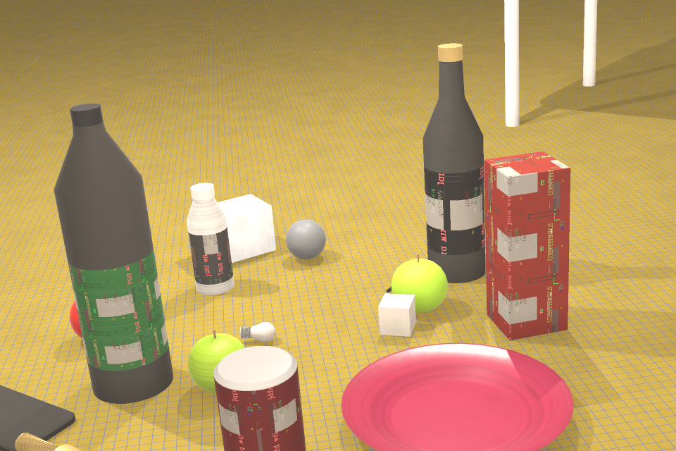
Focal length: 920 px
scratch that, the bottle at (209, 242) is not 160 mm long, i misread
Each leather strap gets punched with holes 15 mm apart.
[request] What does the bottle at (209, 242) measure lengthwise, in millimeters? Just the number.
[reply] 149
